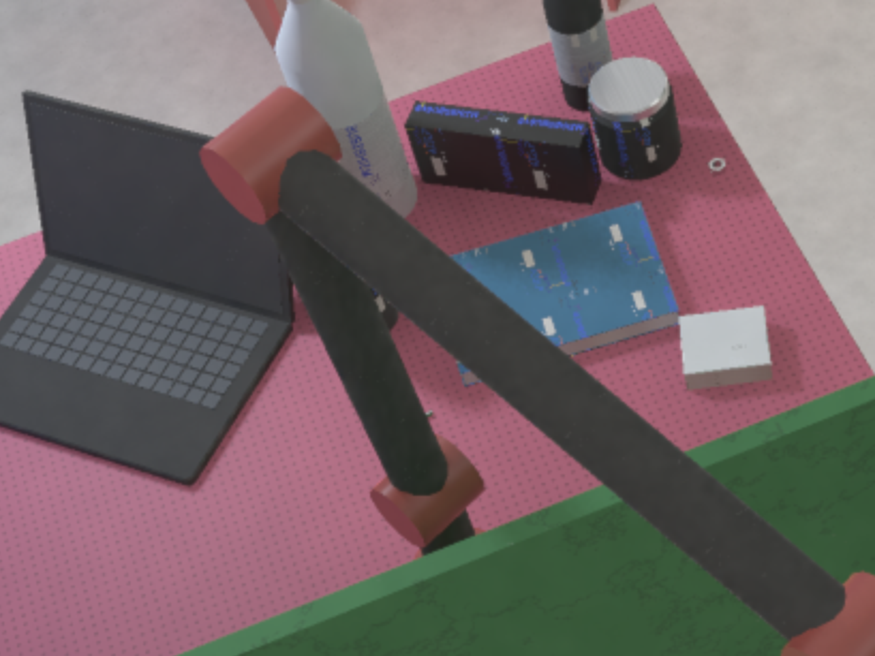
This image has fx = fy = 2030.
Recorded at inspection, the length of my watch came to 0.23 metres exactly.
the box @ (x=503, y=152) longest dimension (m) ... 0.2
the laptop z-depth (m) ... 2.09
